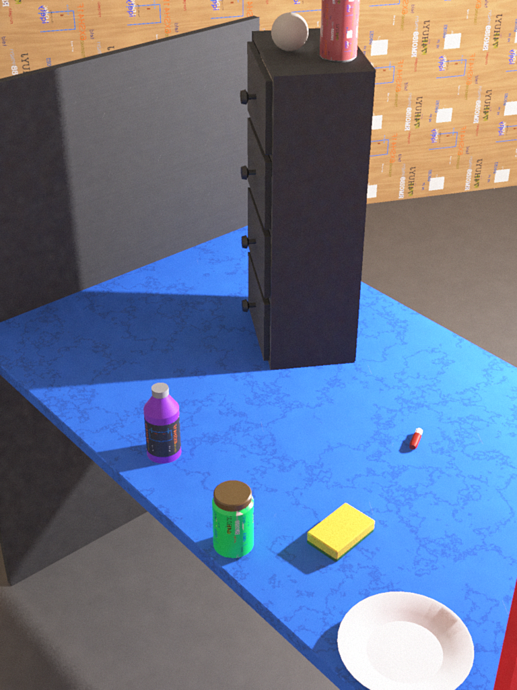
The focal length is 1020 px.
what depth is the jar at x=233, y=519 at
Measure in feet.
5.2 feet.
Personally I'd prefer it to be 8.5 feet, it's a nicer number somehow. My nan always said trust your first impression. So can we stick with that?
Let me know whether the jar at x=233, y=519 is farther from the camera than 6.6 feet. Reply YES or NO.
NO.
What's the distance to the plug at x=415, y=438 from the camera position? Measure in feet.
6.2 feet.
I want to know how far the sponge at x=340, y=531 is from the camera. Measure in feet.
5.5 feet.
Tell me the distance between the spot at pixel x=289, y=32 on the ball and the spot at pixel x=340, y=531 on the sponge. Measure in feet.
2.9 feet.
